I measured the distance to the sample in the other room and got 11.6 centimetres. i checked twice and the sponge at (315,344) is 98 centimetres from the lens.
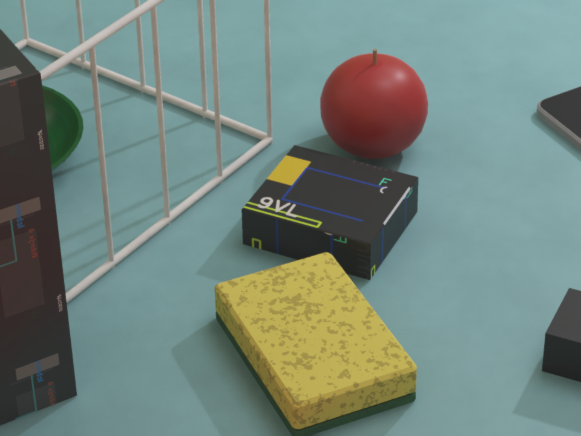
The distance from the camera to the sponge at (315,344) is 98 centimetres.
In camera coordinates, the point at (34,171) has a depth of 89.1 centimetres.
